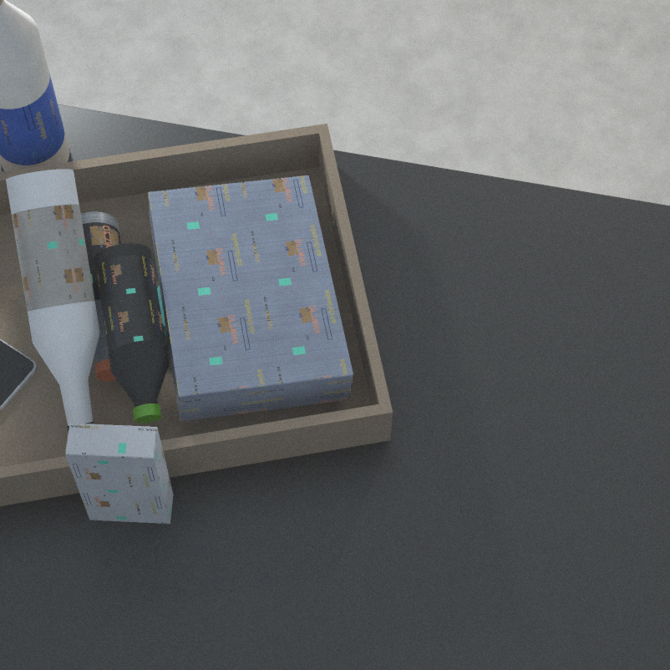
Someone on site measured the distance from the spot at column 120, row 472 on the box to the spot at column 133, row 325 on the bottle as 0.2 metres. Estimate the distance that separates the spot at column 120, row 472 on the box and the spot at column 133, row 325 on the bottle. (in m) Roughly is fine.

0.2 metres

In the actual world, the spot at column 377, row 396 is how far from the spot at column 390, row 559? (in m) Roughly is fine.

0.2 metres

